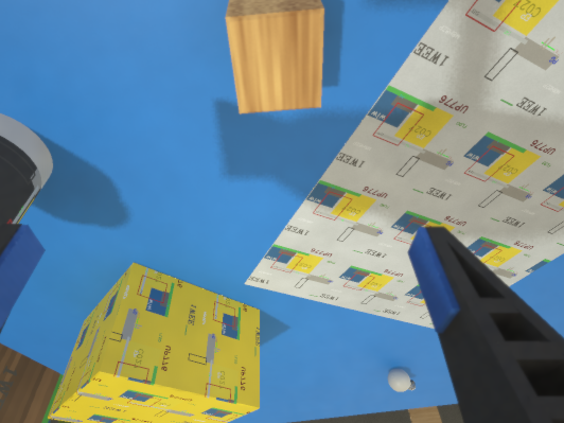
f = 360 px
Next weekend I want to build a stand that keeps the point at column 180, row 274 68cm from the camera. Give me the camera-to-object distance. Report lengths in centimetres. 28.4
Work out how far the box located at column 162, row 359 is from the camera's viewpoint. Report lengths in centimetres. 24.3
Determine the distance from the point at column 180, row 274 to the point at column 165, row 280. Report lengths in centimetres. 1.2
